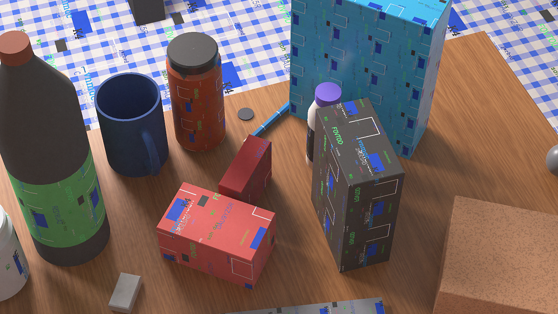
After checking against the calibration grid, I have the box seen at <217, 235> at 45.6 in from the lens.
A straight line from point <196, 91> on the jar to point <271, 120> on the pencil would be 6.8 in long.
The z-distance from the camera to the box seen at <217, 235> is 45.6 in.
